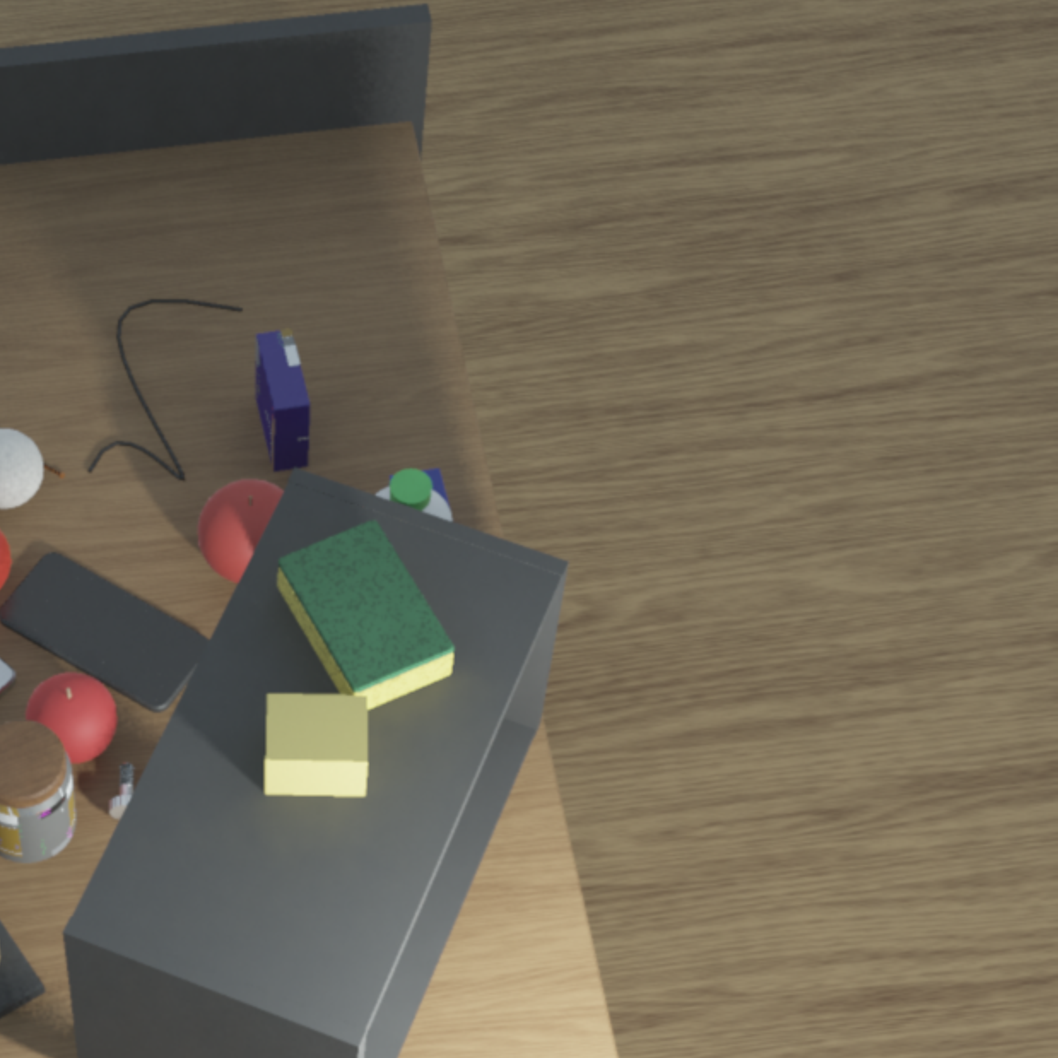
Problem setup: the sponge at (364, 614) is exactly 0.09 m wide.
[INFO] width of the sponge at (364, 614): 0.09 m.
